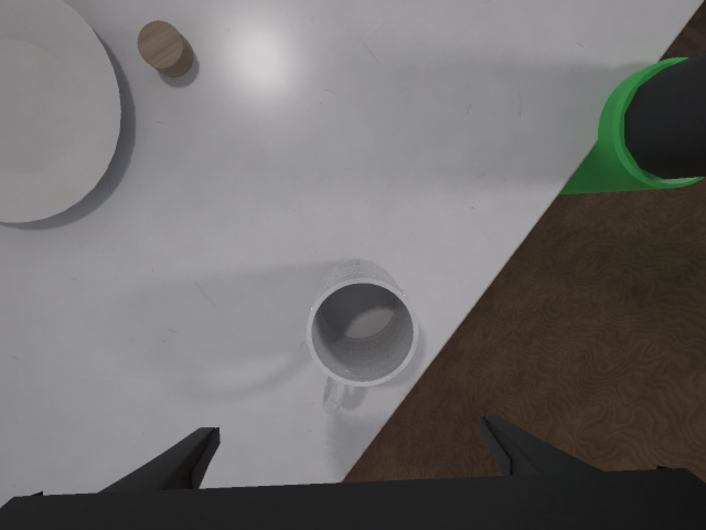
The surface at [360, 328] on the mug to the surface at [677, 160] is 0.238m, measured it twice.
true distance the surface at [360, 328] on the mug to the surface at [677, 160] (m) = 0.238
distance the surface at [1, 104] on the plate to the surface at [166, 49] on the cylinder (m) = 0.133
